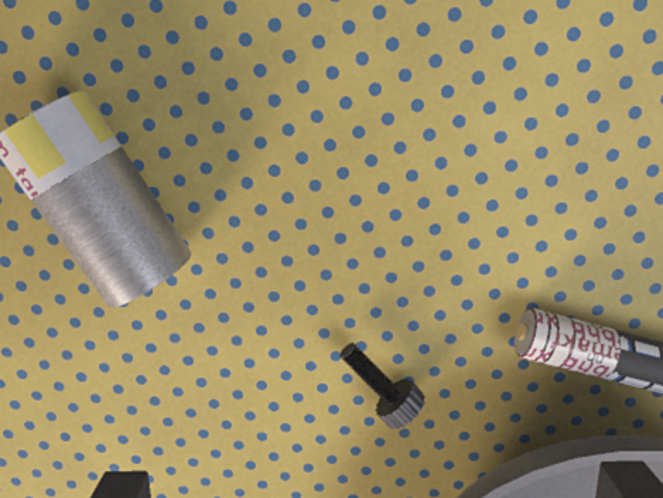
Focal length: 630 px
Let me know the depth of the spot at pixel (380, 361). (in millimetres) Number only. 192
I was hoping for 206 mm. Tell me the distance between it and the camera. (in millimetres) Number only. 192
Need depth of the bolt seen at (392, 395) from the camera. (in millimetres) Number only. 185
